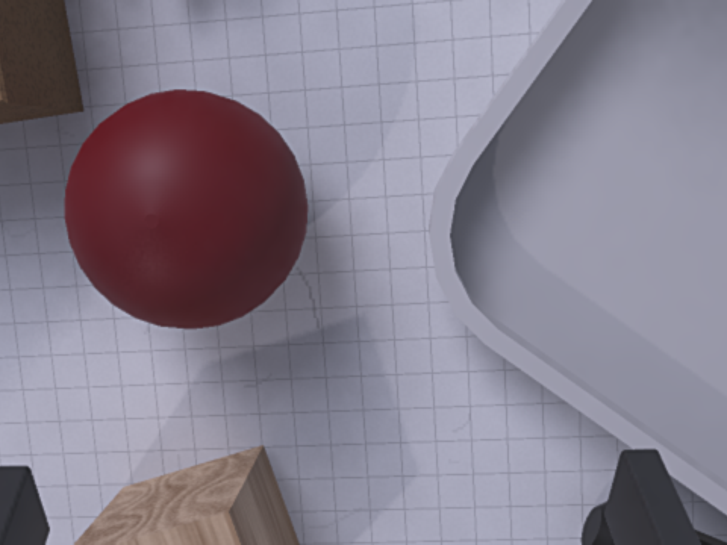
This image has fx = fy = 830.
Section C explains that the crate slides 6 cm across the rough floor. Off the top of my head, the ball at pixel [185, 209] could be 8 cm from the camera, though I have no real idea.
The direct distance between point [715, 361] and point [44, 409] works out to 19 cm.
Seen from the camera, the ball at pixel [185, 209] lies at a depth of 17 cm.
